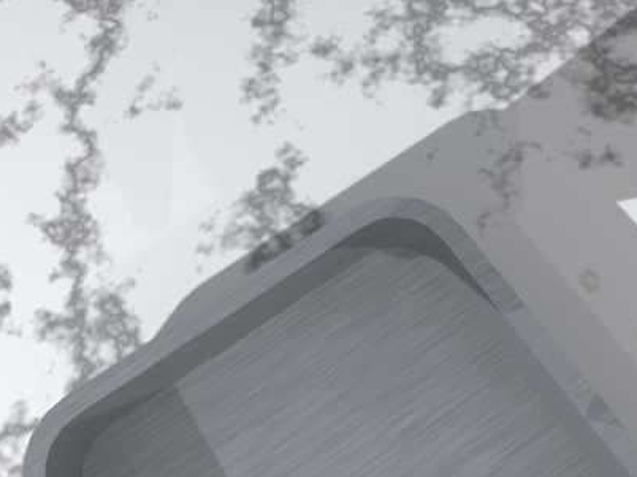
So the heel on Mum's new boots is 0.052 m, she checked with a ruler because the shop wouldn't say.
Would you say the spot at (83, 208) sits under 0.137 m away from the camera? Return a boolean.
False

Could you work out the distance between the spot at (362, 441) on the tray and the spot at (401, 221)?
0.053 m

